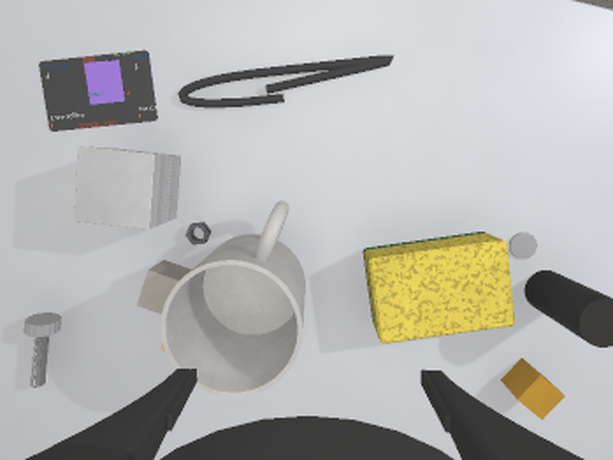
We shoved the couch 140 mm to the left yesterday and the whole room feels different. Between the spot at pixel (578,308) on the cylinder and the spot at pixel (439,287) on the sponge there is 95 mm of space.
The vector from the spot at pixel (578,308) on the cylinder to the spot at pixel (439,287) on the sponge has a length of 95 mm.
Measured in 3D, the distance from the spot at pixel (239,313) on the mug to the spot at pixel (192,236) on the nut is 81 mm.
